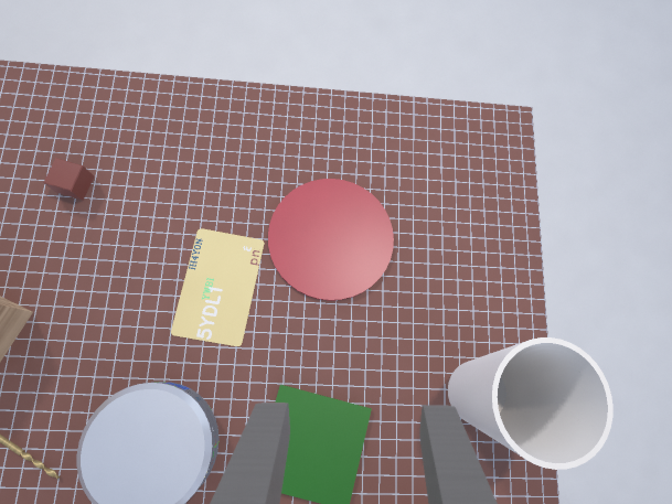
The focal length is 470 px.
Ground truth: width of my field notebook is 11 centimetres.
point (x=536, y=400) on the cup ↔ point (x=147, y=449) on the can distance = 26.2 centimetres
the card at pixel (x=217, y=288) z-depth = 37.2 centimetres
